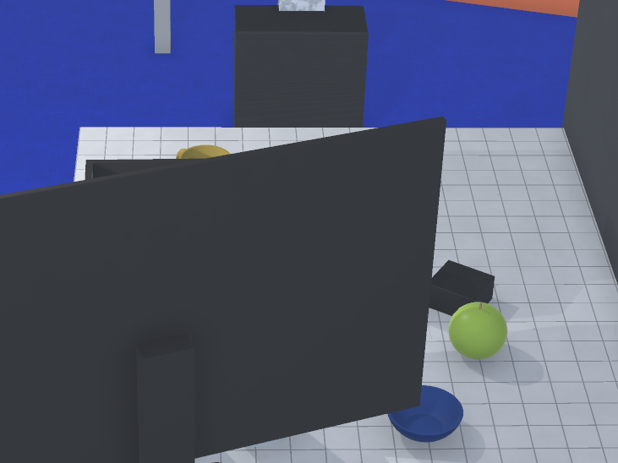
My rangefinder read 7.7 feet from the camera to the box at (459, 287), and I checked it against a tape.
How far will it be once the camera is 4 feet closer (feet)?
3.7 feet
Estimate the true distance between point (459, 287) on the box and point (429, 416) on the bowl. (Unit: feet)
approximately 0.8 feet
